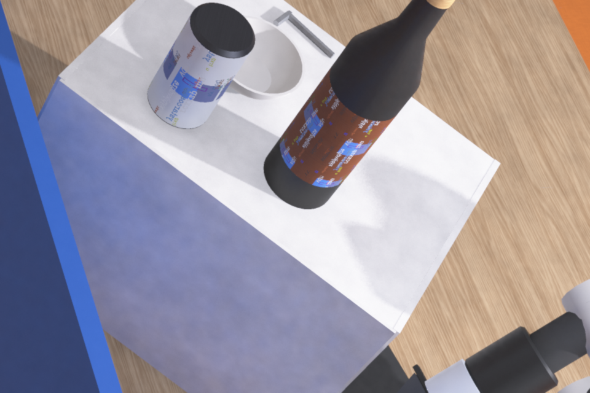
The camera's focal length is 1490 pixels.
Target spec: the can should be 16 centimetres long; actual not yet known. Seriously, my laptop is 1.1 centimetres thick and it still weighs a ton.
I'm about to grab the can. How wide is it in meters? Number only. 0.06
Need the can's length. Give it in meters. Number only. 0.13
